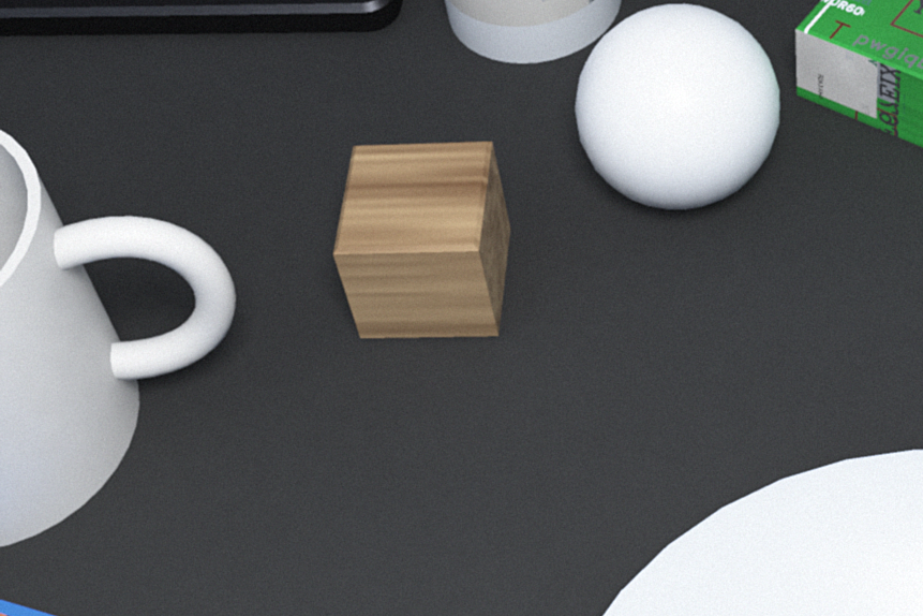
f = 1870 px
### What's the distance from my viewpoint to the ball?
18.8 inches

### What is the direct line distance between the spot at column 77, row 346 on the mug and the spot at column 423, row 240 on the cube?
3.5 inches

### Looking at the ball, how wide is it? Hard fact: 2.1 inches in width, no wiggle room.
2.1 inches

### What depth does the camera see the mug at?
18.1 inches

